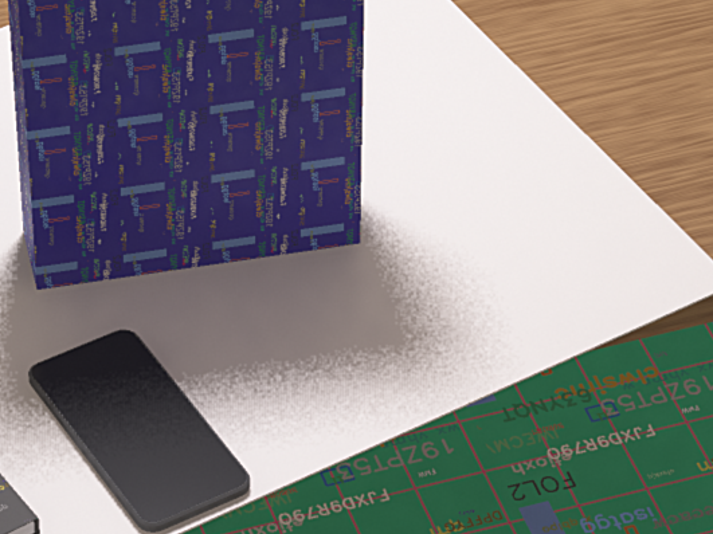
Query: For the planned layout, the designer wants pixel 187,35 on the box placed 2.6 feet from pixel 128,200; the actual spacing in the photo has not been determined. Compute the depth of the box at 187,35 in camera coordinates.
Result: 7.2 feet
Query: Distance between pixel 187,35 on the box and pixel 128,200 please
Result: 0.4 feet
